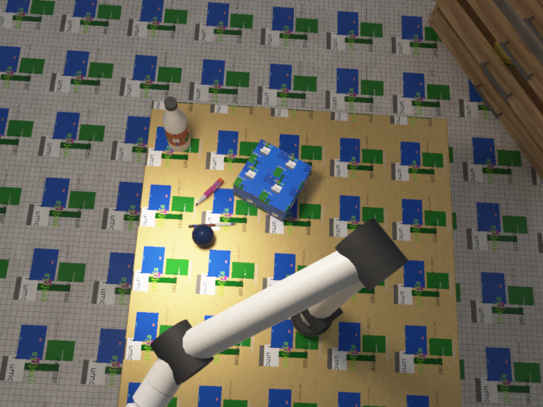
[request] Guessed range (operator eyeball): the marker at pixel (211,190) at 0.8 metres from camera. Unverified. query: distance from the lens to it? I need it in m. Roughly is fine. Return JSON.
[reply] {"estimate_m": 1.6}
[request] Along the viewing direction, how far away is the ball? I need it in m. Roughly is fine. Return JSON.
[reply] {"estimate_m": 1.5}
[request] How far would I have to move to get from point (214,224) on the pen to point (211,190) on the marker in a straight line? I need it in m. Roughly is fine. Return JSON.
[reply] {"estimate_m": 0.1}
